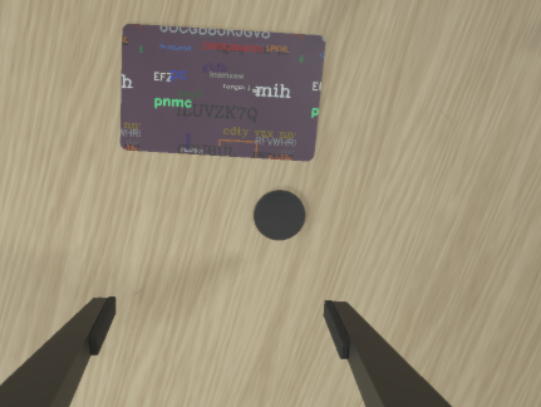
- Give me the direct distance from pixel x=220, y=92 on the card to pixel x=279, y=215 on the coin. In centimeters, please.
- 6.1 cm.
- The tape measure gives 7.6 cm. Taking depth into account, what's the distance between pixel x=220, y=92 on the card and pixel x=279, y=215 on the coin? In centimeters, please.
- 7.6 cm.
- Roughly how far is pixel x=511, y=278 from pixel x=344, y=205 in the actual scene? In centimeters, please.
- 10.8 cm.
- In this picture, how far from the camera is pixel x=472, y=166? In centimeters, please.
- 30.4 cm.
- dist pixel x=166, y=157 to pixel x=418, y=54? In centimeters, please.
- 14.6 cm.
